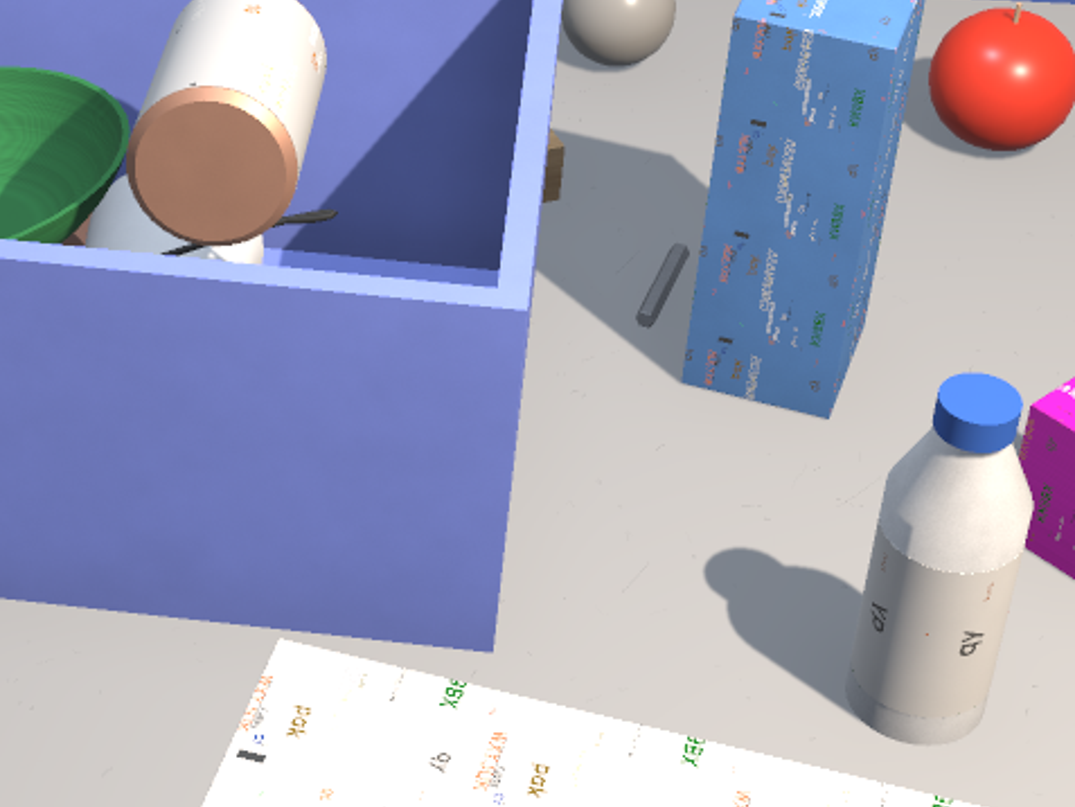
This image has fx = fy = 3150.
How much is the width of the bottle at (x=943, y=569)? My estimate is 2.1 inches.
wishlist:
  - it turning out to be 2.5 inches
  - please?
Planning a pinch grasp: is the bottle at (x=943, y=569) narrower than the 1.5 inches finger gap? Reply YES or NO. NO
